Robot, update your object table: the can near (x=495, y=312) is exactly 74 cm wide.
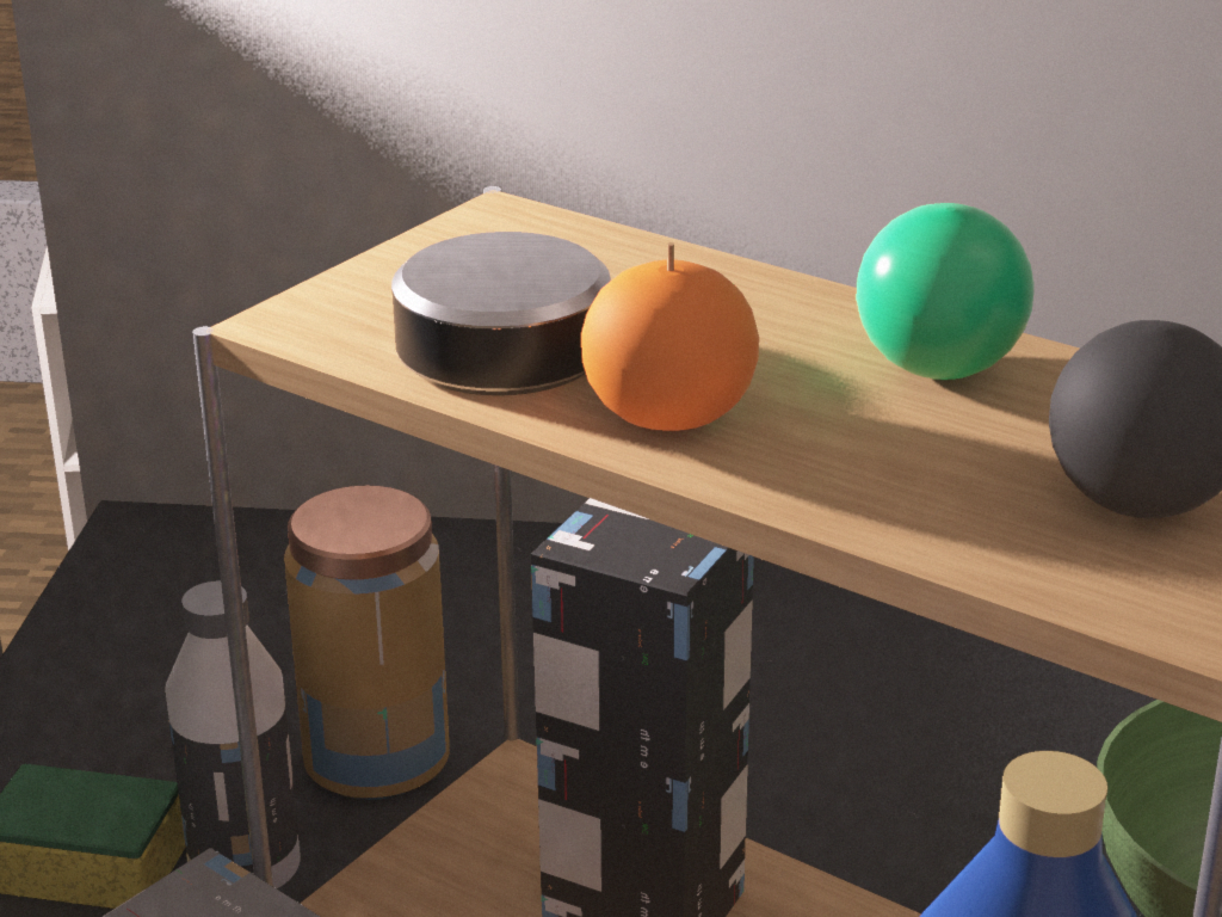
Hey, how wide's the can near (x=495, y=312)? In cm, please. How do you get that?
74 cm can't be right, so I'll go by the picture.
Distance from the camera ≈ 81.1 cm
Edges: (394, 313), (586, 313)
Size in pixels = 586 − 394 = 192 px
Focal length ≈ 2140 px
Actual size = distance from the camera × size in pixels / focal length = 81.1 × 192 / 2140 = 7.3 cm
